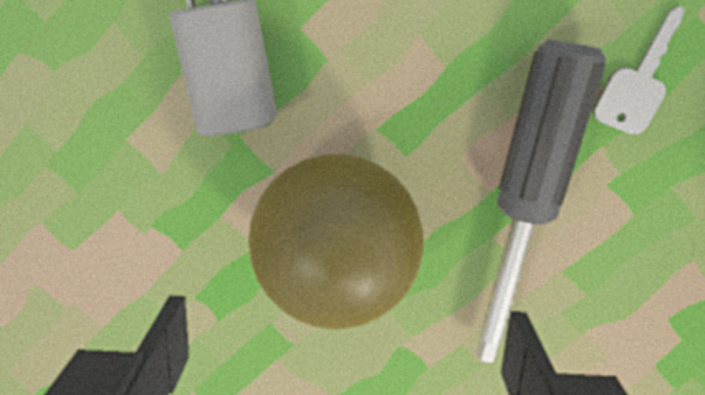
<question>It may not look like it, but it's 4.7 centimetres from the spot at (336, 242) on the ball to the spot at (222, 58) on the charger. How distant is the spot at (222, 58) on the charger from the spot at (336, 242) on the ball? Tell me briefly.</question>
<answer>4.7 centimetres</answer>
